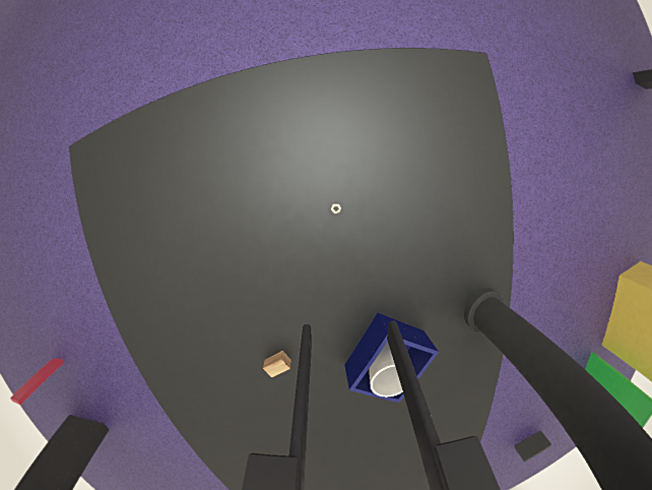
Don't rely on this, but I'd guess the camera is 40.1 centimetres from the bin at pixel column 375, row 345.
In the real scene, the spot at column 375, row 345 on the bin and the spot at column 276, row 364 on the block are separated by 17.7 centimetres, point to point.
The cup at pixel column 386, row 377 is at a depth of 44.1 centimetres.
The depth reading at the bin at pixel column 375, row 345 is 41.4 centimetres.
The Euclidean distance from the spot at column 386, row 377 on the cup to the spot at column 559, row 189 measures 157.5 centimetres.
